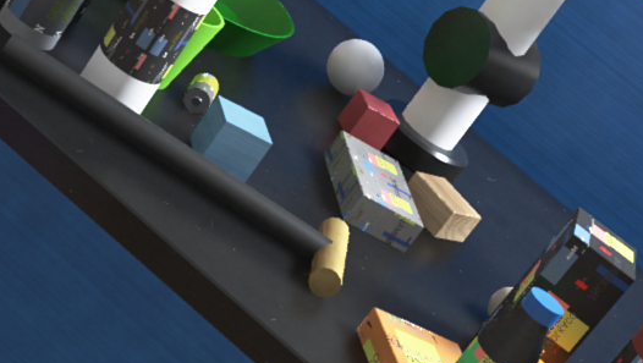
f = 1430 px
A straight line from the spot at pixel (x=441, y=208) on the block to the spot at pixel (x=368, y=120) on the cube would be 149 mm long.
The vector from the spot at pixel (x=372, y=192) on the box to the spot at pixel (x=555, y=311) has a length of 339 mm.
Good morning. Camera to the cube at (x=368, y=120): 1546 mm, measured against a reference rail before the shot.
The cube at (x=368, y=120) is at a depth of 1546 mm.
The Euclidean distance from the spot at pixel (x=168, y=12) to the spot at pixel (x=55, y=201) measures 1017 mm.
